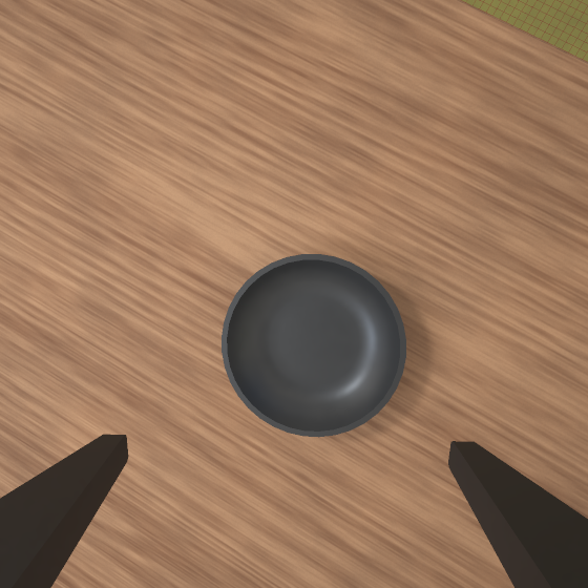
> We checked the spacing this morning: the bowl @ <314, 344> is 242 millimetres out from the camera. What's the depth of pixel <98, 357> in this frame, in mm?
267
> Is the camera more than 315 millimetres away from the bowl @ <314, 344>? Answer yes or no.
no
